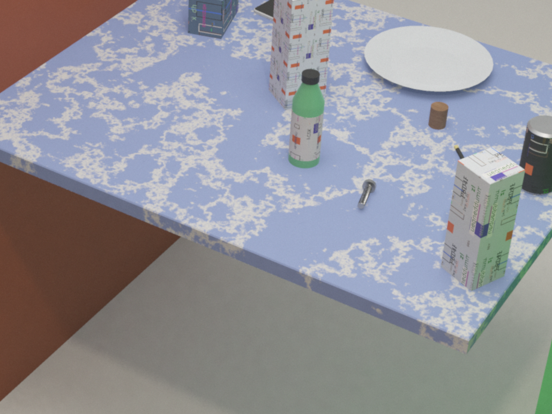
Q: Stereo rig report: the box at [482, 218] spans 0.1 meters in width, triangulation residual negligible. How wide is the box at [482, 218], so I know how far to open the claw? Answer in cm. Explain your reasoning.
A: Physical span = 10.0 cm, as given
So the width is 10.0 cm.
